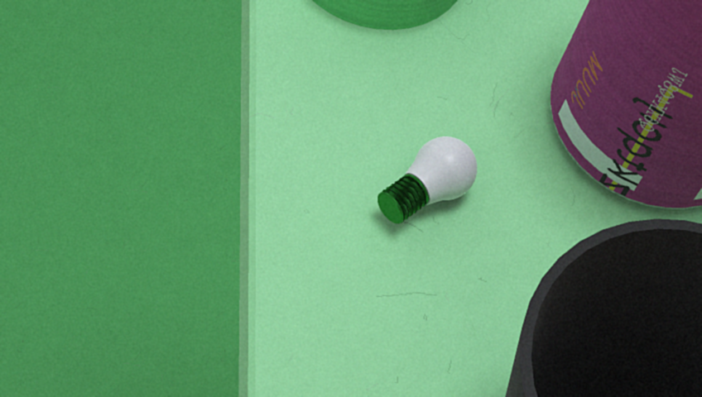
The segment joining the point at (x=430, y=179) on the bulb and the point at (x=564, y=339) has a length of 8 centimetres.
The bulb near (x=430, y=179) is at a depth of 51.6 centimetres.
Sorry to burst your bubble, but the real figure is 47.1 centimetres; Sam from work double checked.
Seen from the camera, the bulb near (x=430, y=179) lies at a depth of 47.1 centimetres.
